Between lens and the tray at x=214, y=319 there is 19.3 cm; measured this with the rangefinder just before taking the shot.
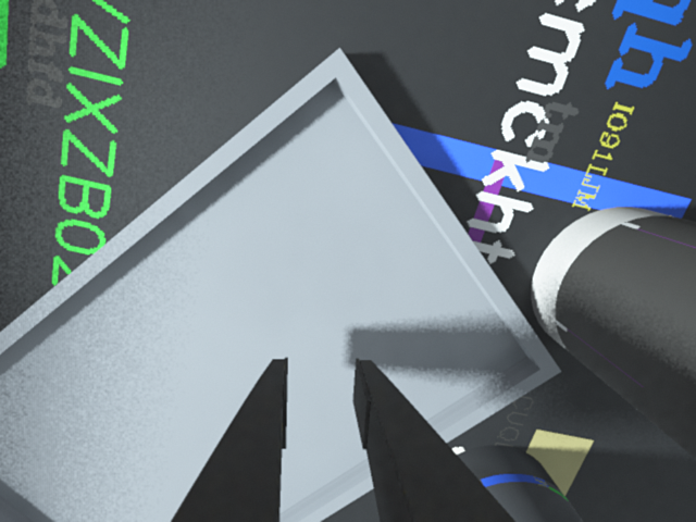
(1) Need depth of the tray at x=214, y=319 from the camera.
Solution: 19.3 cm
